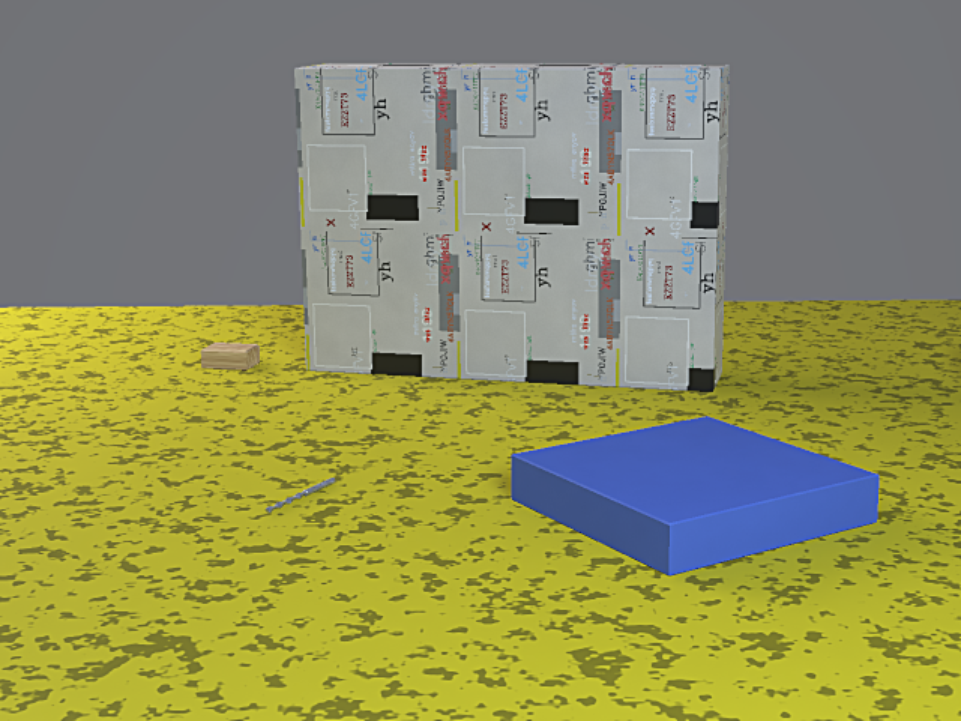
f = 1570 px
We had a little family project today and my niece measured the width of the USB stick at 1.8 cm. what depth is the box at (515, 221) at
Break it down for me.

Actual size ≈ 27.9 cm
Edge pixels: (301, 228), (724, 228)
Size in pixels = 724 - 301 = 423 px
Distance = focal length · actual size / size in pixels = 1570 · 27.9 / 423 = 103.6 cm
